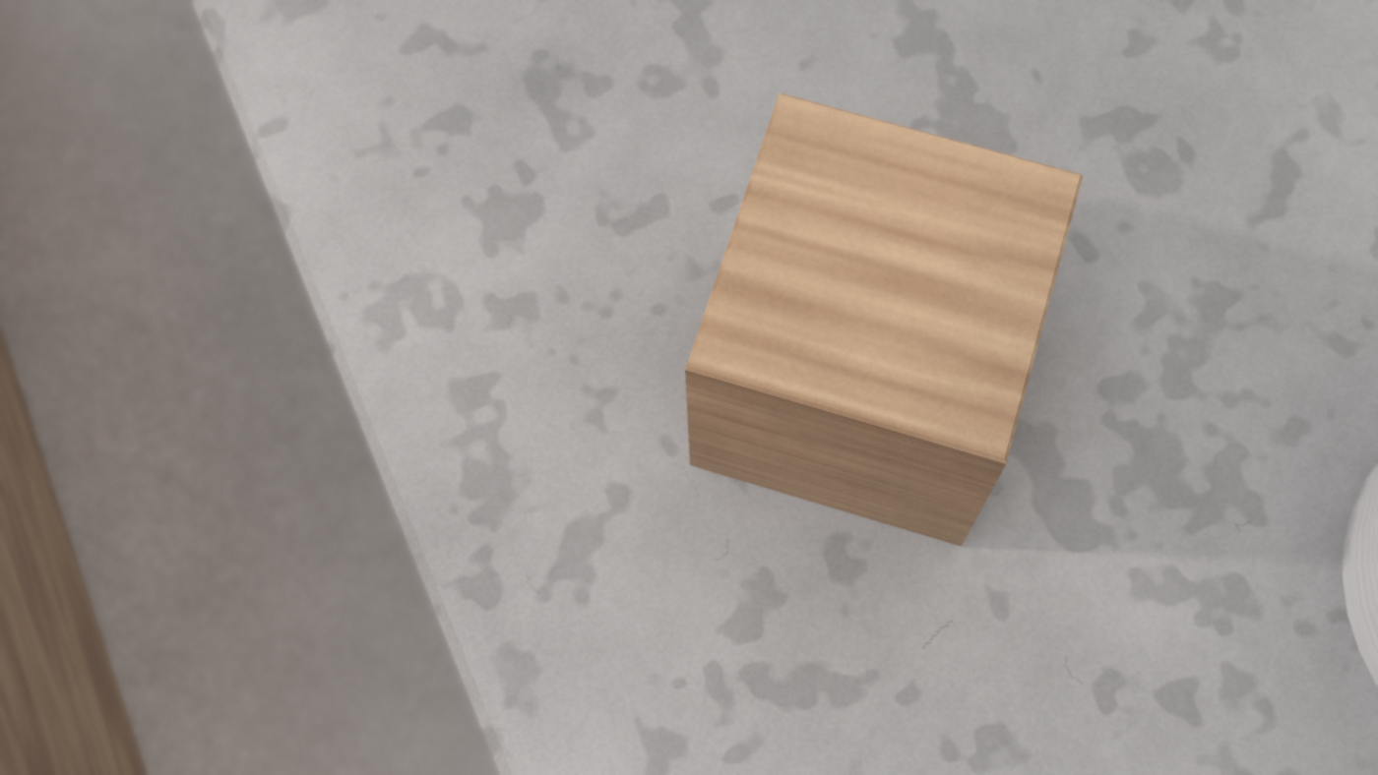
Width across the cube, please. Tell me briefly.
Approximately 46 mm.
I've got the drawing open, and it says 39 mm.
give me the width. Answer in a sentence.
No need to estimate: it's 39 mm.
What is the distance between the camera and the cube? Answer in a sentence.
The camera is 202 mm from the cube.
